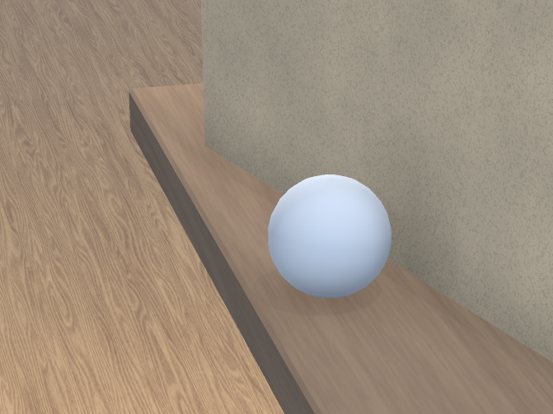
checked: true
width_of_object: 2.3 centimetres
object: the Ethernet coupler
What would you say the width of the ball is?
5.5 centimetres
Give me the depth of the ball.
80.5 centimetres
